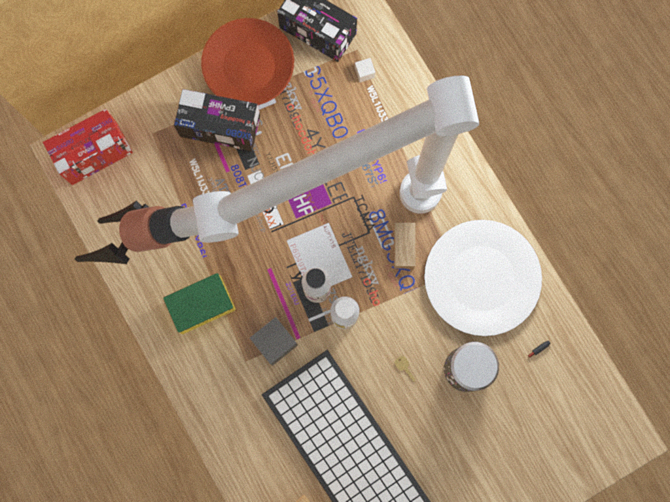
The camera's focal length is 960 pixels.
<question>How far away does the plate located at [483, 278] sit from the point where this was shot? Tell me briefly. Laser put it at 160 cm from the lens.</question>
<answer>160 cm.</answer>
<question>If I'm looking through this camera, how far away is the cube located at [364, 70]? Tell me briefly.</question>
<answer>164 cm.</answer>
